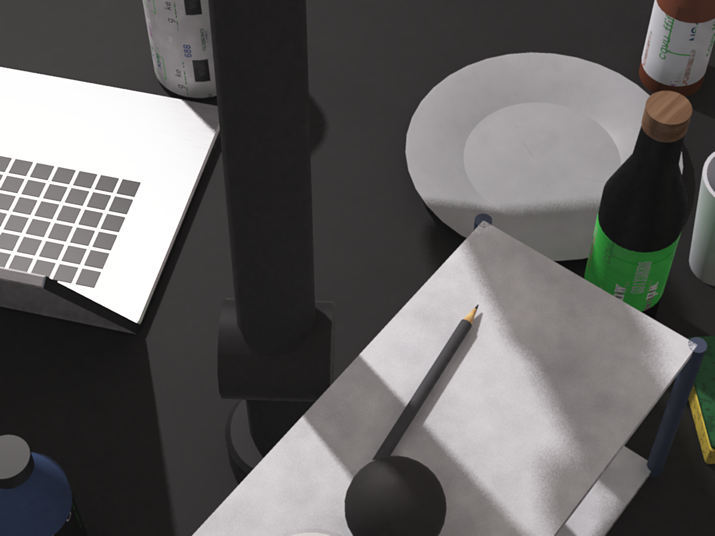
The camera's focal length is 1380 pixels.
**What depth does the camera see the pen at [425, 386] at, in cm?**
83.6 cm.

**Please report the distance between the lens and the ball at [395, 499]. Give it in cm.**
73.8 cm.

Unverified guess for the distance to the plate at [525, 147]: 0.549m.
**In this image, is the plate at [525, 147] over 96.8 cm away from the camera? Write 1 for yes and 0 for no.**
1

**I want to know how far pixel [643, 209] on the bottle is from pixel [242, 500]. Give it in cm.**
34.5 cm.

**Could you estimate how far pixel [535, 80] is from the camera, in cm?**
121.2 cm.

